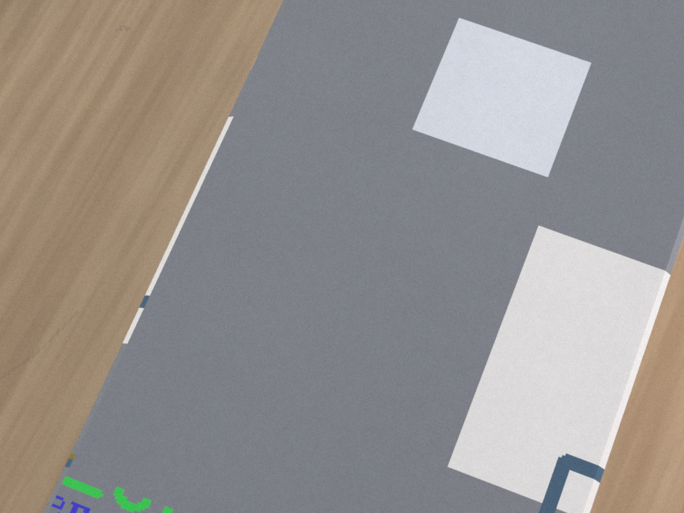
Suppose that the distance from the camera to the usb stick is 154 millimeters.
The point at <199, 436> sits 163 millimeters from the camera.
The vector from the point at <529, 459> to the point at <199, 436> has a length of 38 millimeters.
